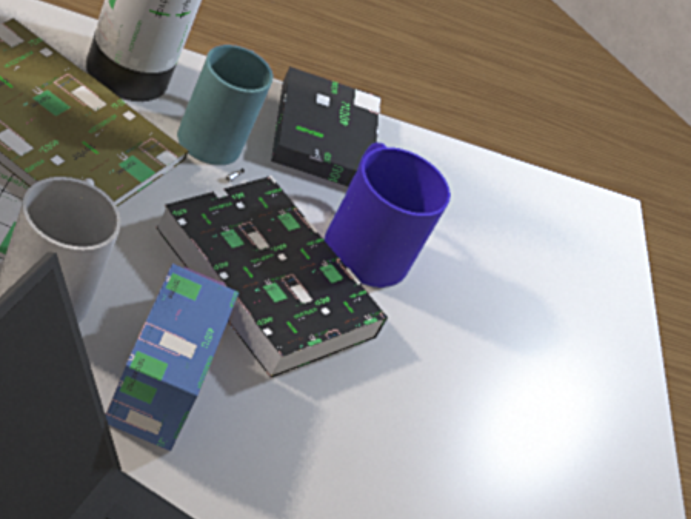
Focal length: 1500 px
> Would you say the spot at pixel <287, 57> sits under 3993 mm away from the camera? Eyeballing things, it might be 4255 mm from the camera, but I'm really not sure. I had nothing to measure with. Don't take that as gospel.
yep
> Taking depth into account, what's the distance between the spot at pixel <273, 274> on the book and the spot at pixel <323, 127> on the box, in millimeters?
244 mm
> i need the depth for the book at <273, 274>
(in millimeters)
1360 mm
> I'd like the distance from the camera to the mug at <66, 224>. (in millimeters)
1277 mm
